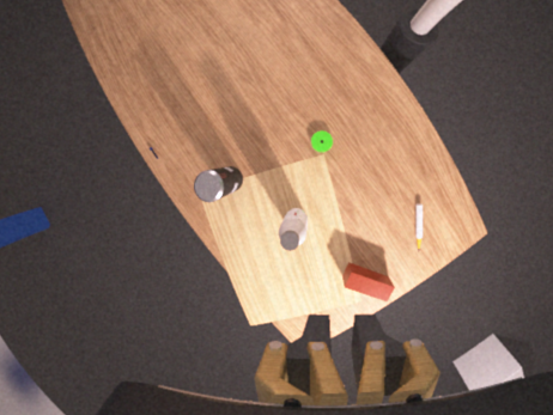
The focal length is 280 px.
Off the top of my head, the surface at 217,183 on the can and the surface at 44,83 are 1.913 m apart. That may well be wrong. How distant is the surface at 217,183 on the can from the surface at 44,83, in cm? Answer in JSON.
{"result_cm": 206.1}
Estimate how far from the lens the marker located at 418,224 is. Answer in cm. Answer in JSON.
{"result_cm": 51.9}
